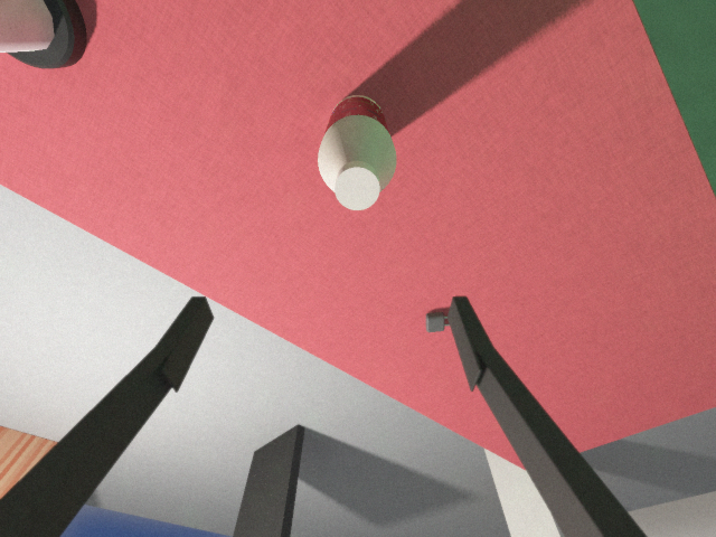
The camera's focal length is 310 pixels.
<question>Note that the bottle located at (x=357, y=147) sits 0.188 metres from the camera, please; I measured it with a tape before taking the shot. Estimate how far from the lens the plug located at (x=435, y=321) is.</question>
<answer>Approximately 0.447 metres</answer>
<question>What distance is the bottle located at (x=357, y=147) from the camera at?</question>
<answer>0.188 metres</answer>
